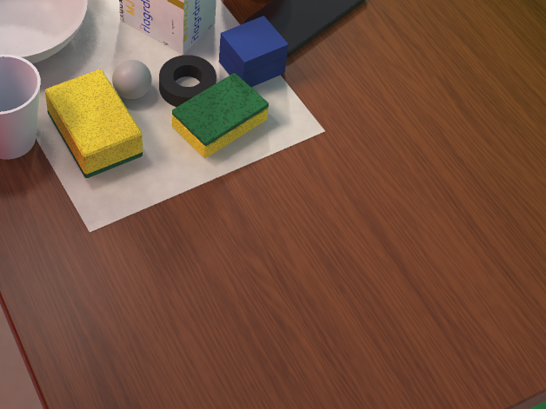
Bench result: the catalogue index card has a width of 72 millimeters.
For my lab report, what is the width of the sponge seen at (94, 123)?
71 millimeters or so.
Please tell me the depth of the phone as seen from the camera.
The phone sits about 1275 millimeters away.
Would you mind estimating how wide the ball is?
About 41 millimeters.
